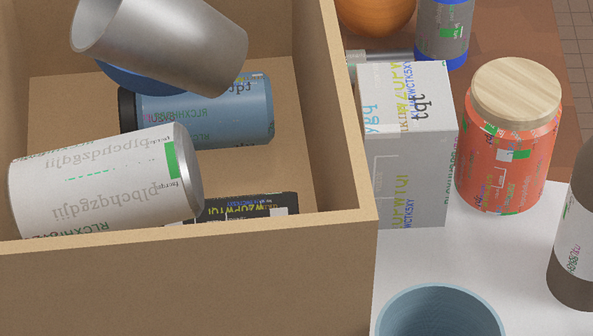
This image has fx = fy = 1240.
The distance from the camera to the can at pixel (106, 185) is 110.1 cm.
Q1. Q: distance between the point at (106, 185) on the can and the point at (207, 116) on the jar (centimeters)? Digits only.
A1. 31.8

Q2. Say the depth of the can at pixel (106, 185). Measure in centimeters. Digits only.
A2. 110.1

